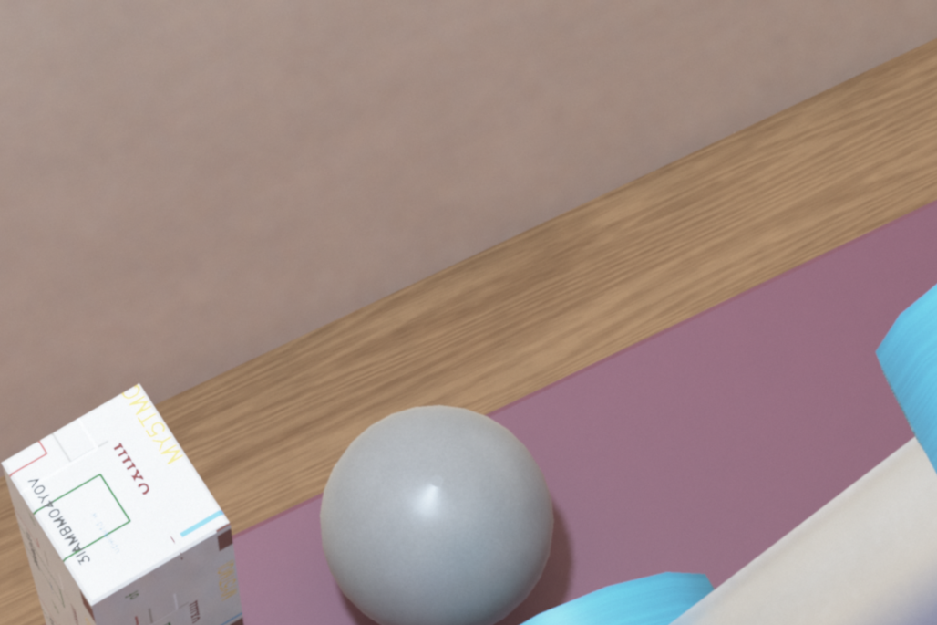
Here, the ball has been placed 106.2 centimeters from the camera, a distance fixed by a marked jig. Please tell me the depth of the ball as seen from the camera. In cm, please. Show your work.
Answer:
Depth = 106.2 cm, as given
No estimate is needed, so the answer is 106.2 cm.
